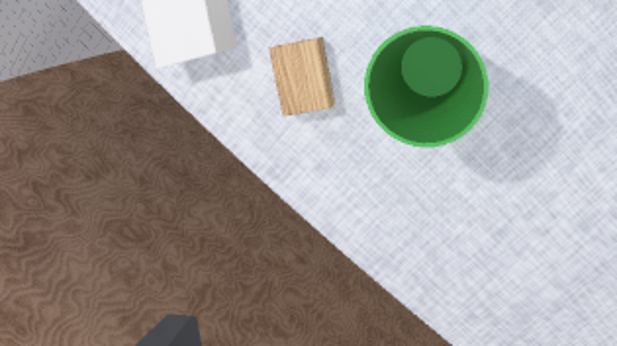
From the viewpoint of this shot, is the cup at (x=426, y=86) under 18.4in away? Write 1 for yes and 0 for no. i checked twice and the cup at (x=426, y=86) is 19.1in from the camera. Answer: 0
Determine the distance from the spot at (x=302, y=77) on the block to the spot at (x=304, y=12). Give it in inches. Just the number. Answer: 2.5
